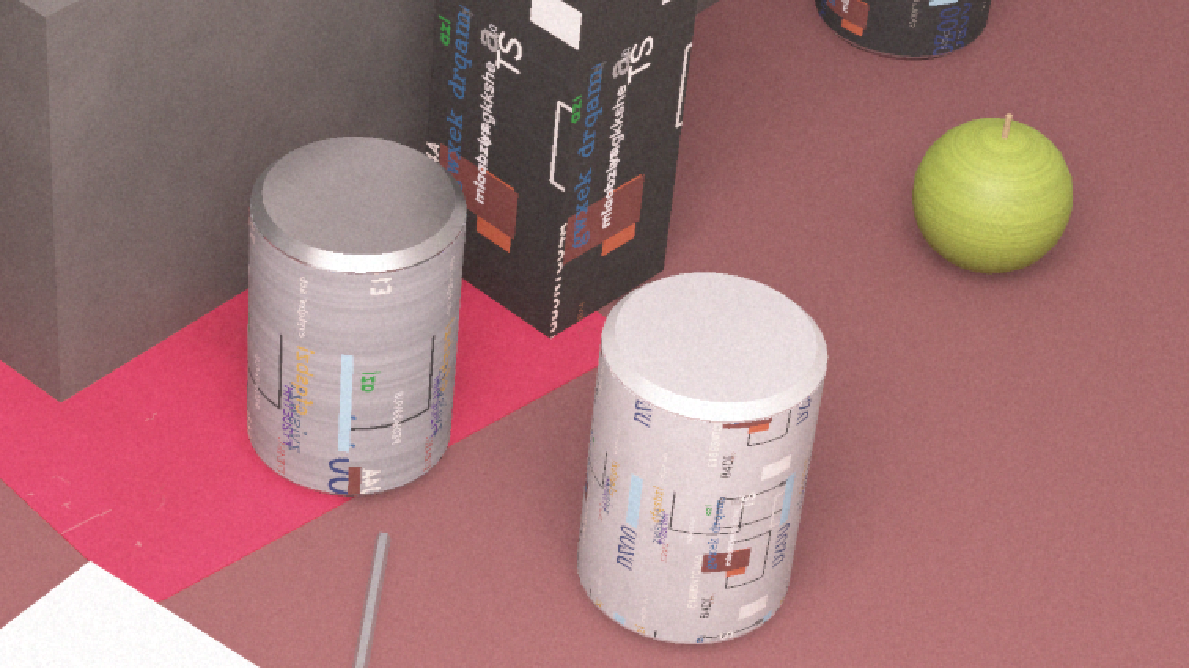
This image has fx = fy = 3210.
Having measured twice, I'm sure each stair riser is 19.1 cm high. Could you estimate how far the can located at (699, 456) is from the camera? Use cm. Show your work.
Real span ≈ 7.2 cm
Opposite edges: (590, 440), (806, 476)
Apparent span = √((806 - 590)² + (476 - 440)²) = 219 px
Depth = focal length · real span / apparent span = 3210 · 7.2 / 219 = 105.5 cm
